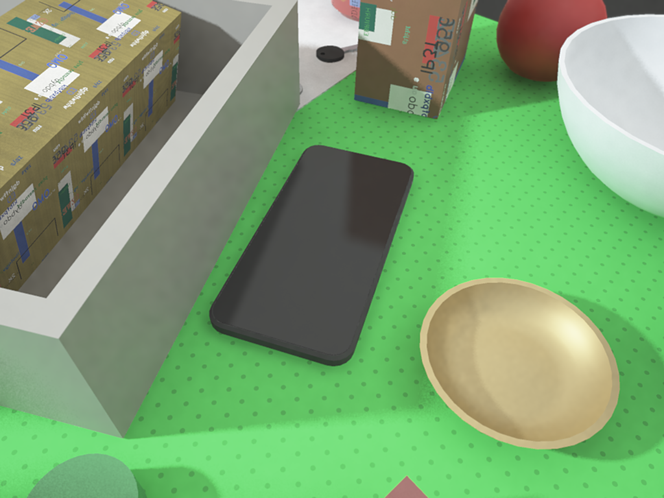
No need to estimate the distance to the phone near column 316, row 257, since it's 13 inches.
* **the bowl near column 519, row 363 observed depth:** 11 inches.
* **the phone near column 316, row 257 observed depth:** 13 inches.
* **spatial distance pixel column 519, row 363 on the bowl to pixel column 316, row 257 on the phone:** 5 inches.
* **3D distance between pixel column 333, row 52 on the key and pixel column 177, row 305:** 13 inches.
